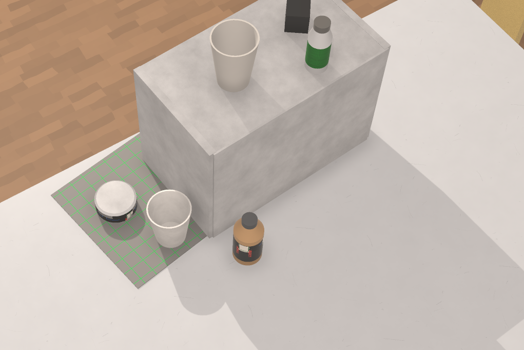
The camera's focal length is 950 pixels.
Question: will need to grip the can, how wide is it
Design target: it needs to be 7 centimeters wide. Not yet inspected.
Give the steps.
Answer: Distance ≈ 190.7 cm
Edge pixels: (94, 201), (136, 201)
Span in the image = 136 − 94 = 42 px
True span = distance × span in the image ÷ focal length = 190.7 × 42 ÷ 950 = 8.4 cm
